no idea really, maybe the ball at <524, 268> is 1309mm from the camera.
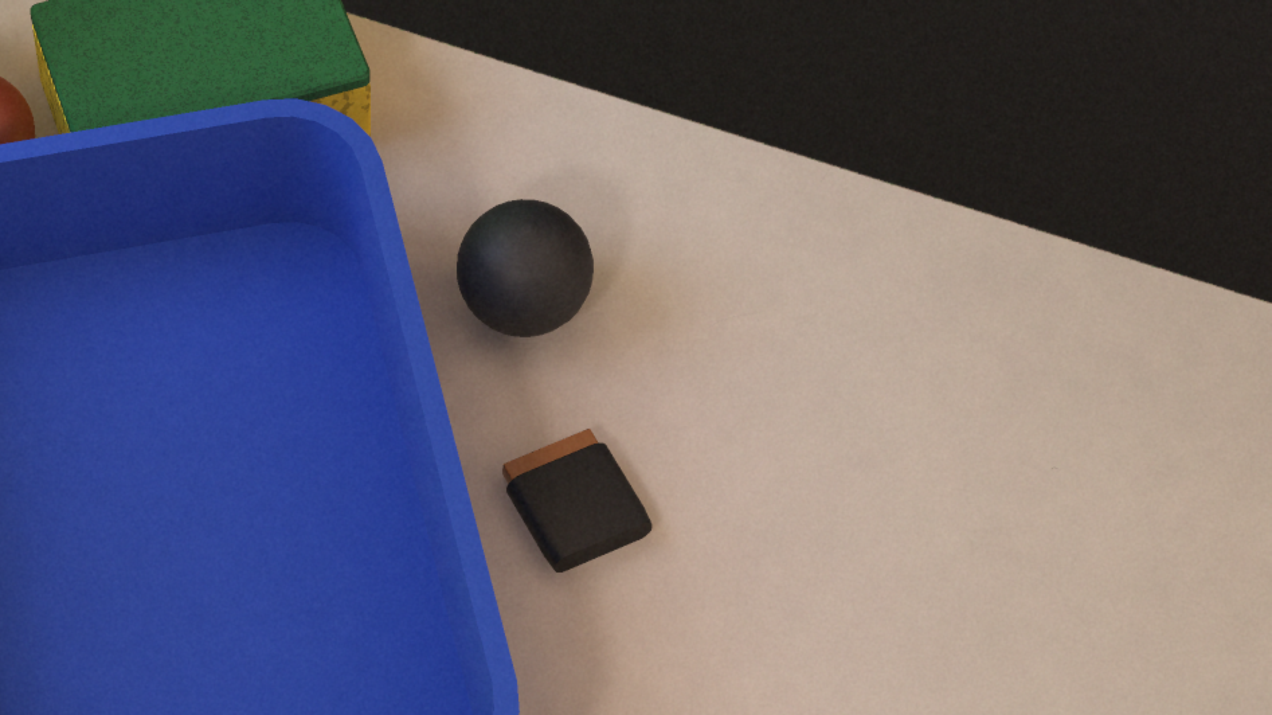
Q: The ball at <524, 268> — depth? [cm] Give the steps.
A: Real span: about 4.2 cm
Opposite edges: (476, 316), (573, 219)
Span in the image = sqrt((573 - 476)^2 + (316 - 219)^2) = 137 px
Focal length: about 3140 px
Depth = focal length * real span / span in the image = 3140 * 4.2 / 137 = 96.3 cm
